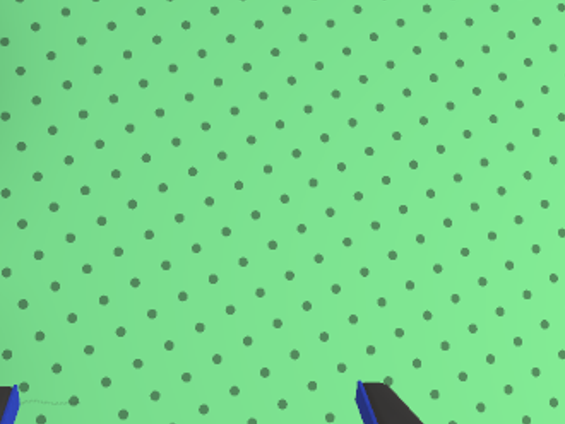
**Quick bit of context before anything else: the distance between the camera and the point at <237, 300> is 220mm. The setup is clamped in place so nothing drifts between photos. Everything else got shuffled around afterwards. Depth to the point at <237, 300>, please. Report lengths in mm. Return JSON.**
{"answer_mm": 220}

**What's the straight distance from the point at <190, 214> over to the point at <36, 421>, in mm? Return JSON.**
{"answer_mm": 83}

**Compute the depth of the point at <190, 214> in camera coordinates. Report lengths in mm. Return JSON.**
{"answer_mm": 218}

